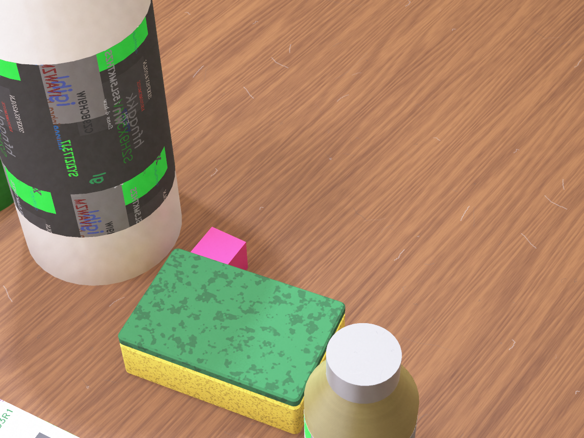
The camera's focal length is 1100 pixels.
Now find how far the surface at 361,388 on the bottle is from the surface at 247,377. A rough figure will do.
10 cm.
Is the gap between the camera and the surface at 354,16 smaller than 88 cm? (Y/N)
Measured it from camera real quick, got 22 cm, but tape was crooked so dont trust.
Y.
